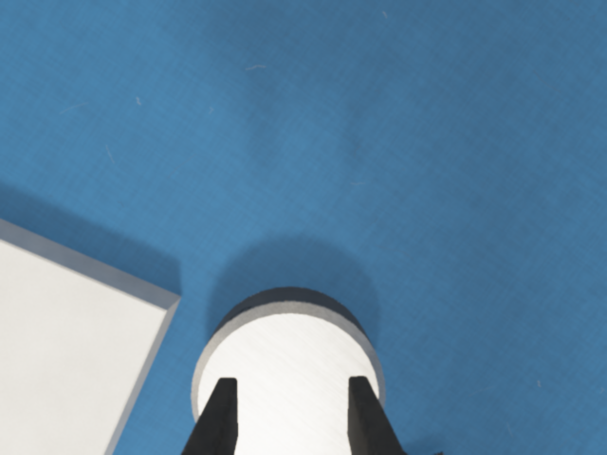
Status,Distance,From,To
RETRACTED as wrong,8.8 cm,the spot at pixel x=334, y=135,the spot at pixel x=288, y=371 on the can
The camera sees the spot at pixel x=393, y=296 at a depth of 19.5 cm.
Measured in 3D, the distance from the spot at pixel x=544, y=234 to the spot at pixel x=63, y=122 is 24.6 cm.
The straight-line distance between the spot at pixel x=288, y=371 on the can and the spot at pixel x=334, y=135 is 11.2 cm.
